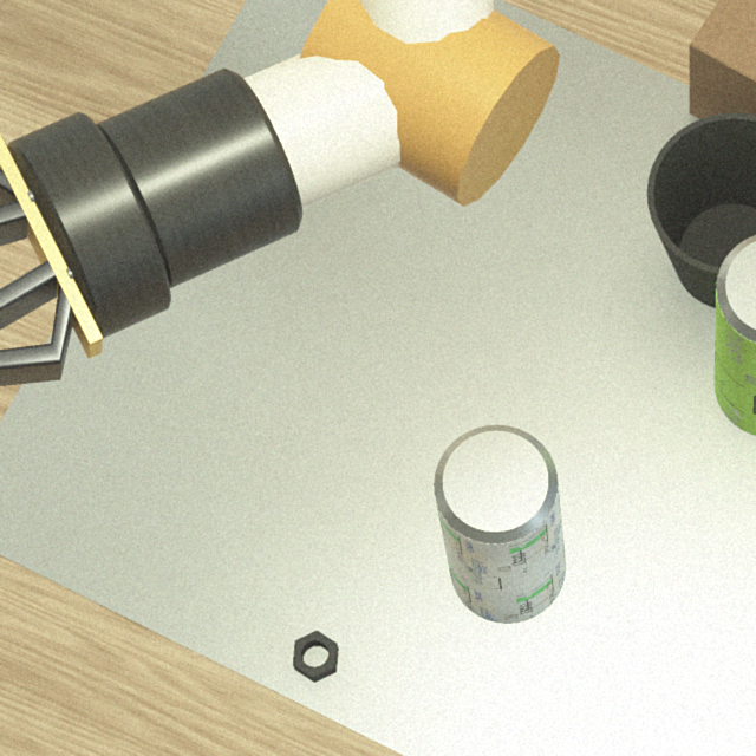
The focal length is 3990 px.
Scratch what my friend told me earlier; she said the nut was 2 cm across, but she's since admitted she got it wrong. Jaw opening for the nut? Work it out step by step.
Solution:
Distance from the camera ≈ 179.9 cm
Endpoints: (293, 666), (337, 646)
Apparent size = √((337 - 293)² + (666 - 646)²) = 48 px
True size = distance from the camera × apparent size / focal length = 179.9 × 48 / 3990 = 2.2 cm
